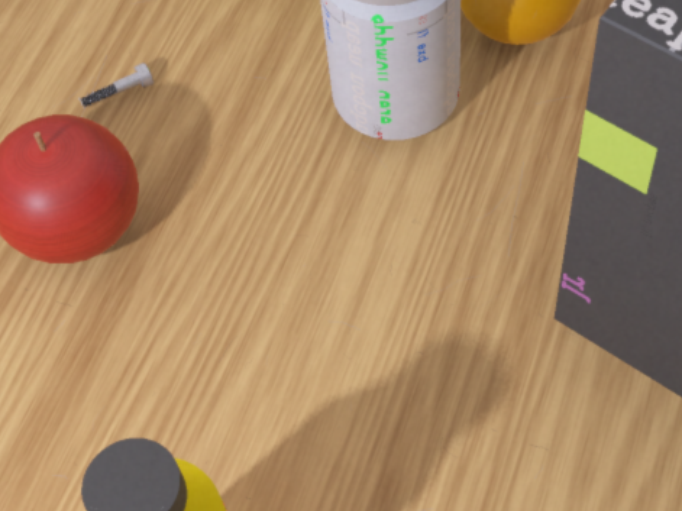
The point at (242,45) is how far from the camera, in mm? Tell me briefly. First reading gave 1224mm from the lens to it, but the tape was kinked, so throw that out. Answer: Estimated at 625mm.
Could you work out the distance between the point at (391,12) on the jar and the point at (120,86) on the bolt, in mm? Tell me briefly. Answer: ~159mm
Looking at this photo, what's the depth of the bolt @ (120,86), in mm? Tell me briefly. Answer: Roughly 607mm.
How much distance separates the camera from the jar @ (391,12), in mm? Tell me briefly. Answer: Roughly 510mm from the viewpoint.
